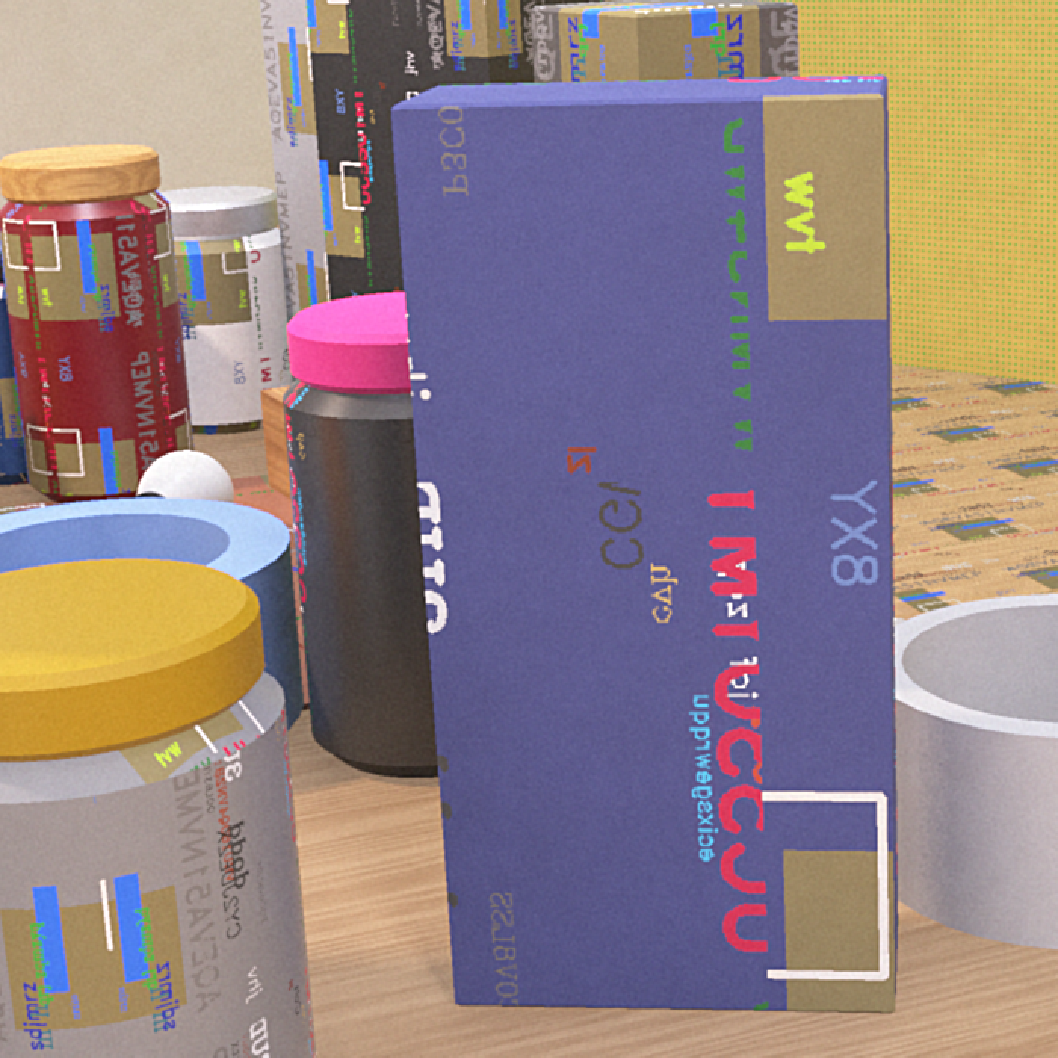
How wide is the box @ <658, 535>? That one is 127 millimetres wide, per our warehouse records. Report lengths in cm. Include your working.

True size ≈ 12.7 cm (your figure)
Answer: 12.7 cm
